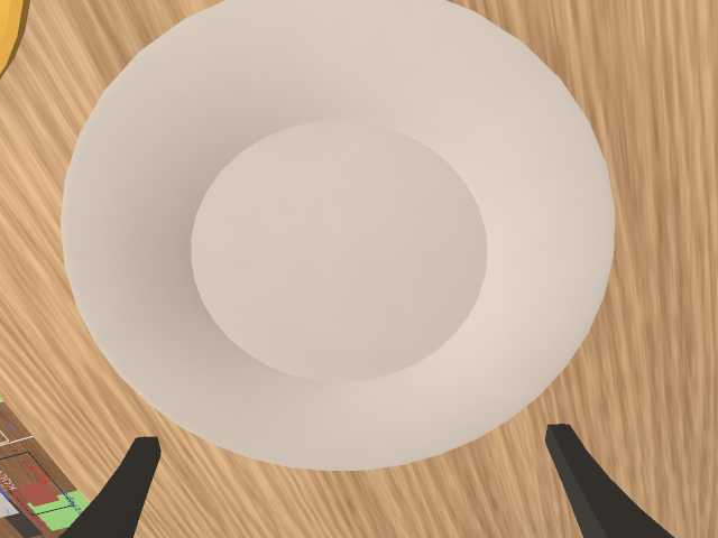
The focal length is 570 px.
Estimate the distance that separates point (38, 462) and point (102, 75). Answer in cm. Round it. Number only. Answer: 121
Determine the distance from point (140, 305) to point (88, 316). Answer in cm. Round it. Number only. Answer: 2
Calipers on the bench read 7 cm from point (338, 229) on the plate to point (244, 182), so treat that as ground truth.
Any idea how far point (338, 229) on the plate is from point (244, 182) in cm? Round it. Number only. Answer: 7
